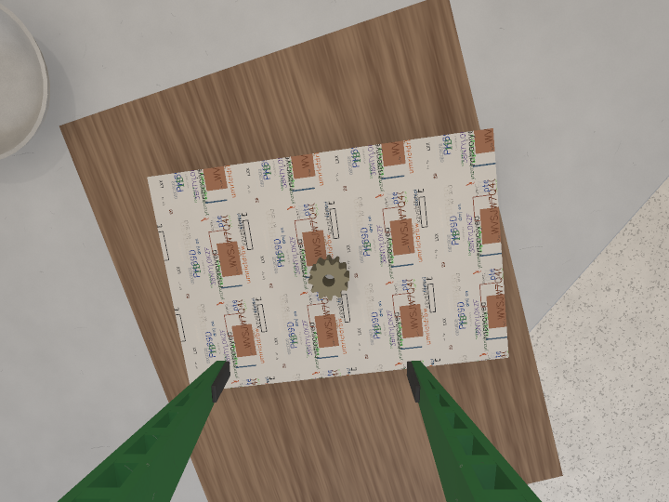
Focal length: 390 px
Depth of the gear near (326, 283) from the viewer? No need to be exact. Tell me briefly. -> Roughly 26 centimeters from the viewpoint.
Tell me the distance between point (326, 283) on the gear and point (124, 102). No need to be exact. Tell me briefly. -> Around 21 centimeters.
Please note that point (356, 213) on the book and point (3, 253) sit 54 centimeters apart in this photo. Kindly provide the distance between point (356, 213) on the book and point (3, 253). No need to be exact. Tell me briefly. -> You said it's 54 centimeters.
